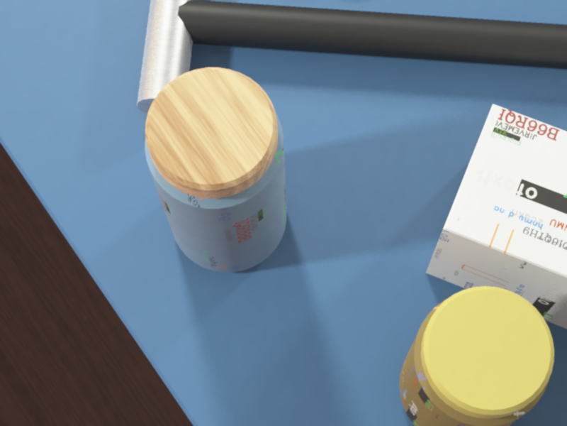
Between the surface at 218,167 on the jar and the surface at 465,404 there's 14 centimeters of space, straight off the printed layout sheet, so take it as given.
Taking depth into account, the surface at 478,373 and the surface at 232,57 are 24.4 centimeters apart.
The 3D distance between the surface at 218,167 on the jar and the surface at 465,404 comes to 14 centimeters.
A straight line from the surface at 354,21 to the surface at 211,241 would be 15.5 centimeters long.
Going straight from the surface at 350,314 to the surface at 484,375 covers 12.2 centimeters.
